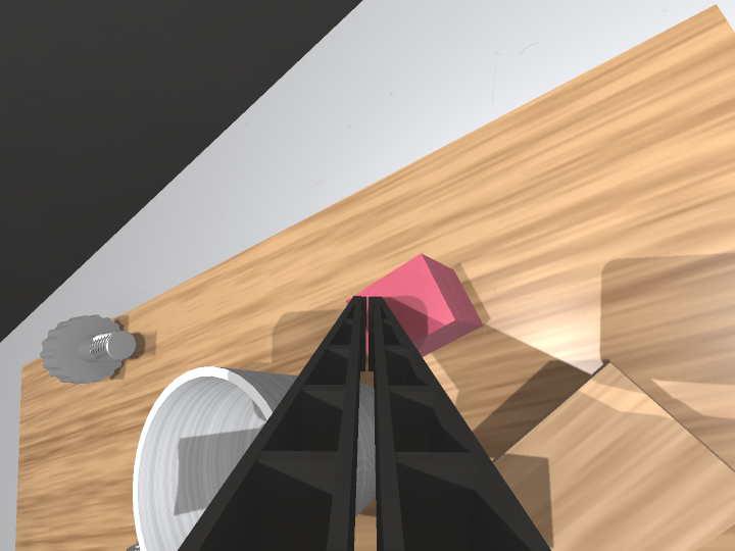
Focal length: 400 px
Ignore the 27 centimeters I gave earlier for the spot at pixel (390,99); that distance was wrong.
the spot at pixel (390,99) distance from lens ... 21.6 centimeters
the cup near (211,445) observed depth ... 15.9 centimeters
